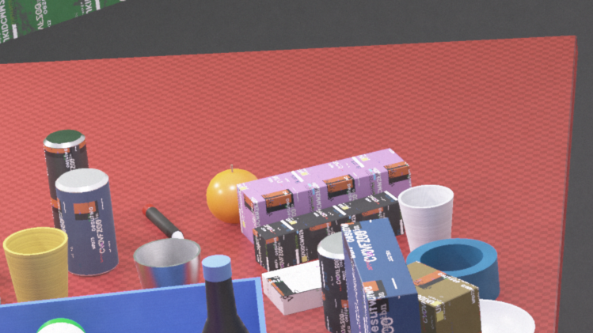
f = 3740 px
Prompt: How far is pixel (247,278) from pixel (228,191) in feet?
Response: about 0.5ft

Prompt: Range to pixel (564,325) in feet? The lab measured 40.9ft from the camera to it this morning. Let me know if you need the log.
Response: 40.9ft

